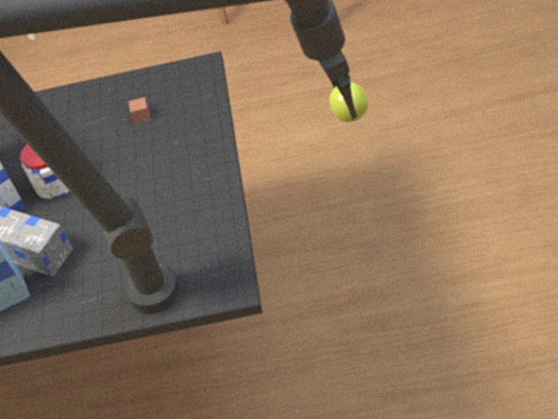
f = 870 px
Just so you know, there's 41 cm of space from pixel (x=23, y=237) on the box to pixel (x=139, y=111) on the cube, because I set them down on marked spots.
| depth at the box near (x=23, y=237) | 164 cm |
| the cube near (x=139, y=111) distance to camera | 189 cm |
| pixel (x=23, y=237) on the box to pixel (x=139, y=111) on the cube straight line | 41 cm |
